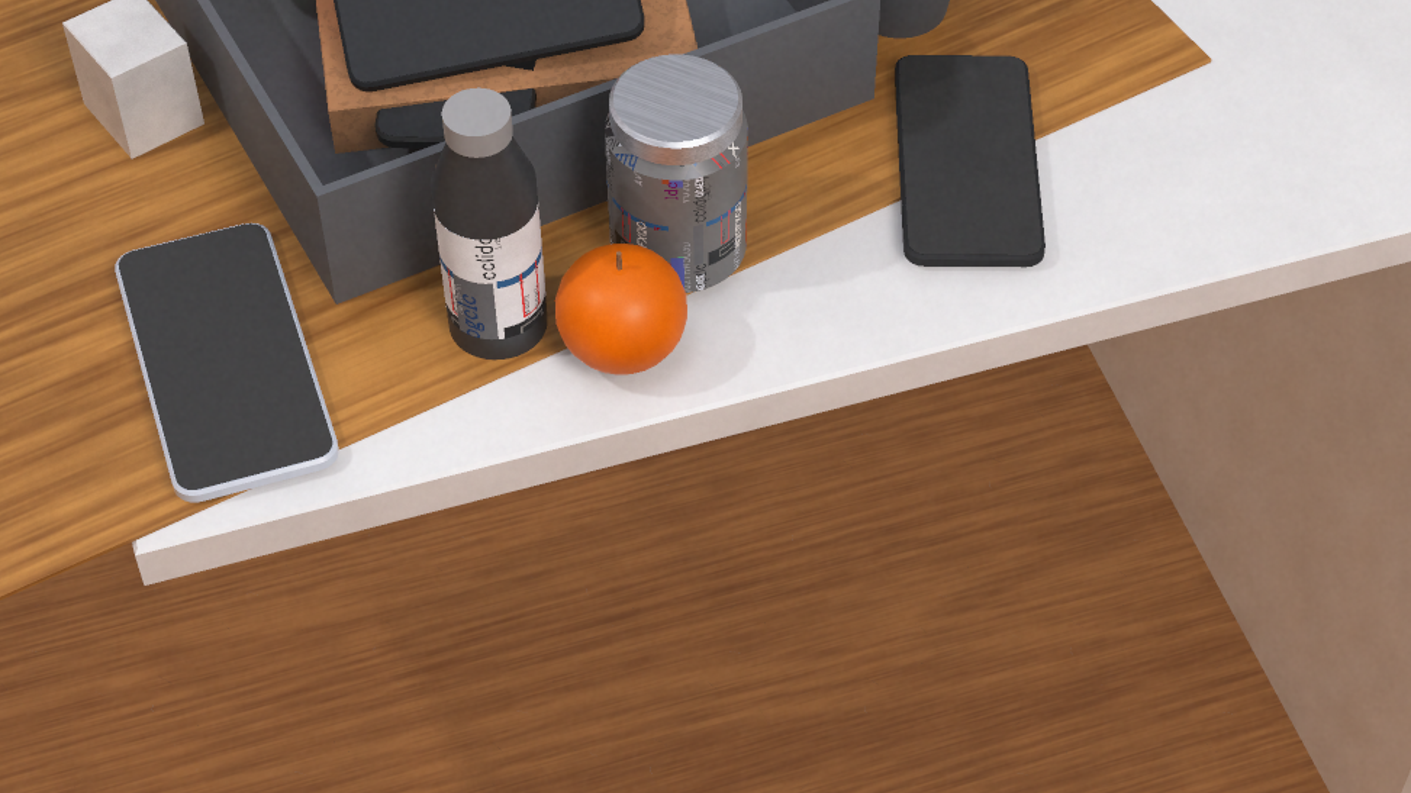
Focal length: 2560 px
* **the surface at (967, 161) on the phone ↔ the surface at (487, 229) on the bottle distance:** 272 mm.
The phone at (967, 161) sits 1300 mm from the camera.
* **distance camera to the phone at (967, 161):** 1300 mm.
